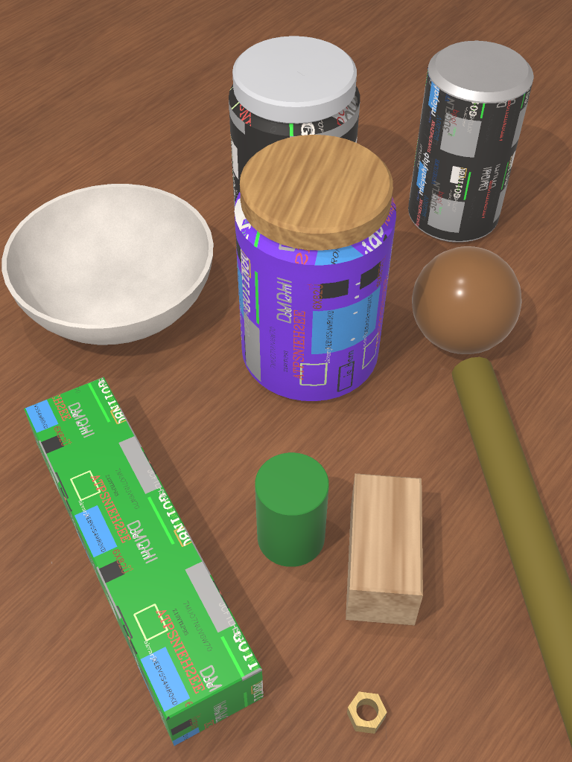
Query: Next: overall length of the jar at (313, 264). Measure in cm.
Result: 15.4 centimetres
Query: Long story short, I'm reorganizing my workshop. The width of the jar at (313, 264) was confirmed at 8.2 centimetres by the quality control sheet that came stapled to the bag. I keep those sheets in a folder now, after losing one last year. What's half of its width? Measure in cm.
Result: 4.1 centimetres
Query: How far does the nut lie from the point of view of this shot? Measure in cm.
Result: 42.4 centimetres
